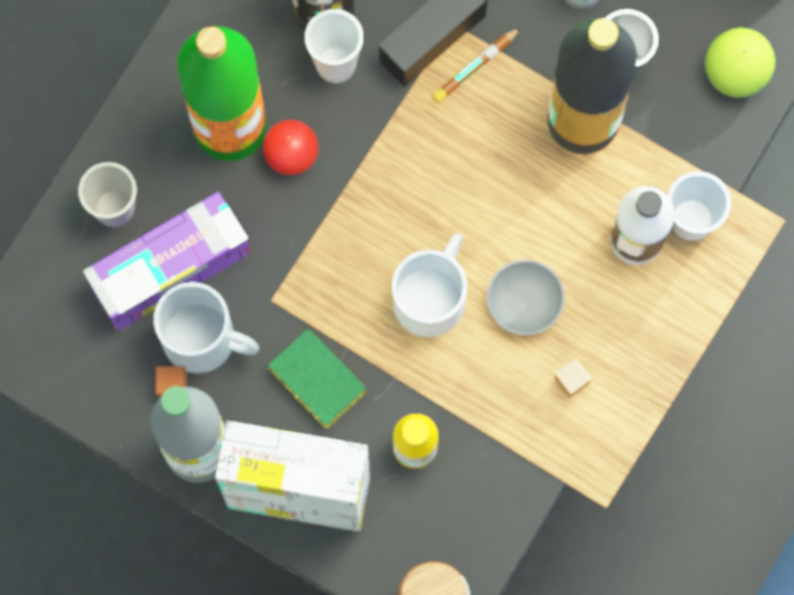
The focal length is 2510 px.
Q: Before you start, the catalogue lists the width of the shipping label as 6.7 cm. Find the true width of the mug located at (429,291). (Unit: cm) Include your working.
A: Depth ≈ 298.3 cm
Opposite edges: (393, 290), (465, 283)
Size in pixels = √((465 - 393)² + (290 - 283)²) = 72 px
Actual size = depth · size in pixels / focal length = 298.3 · 72 / 2510 = 8.6 cm
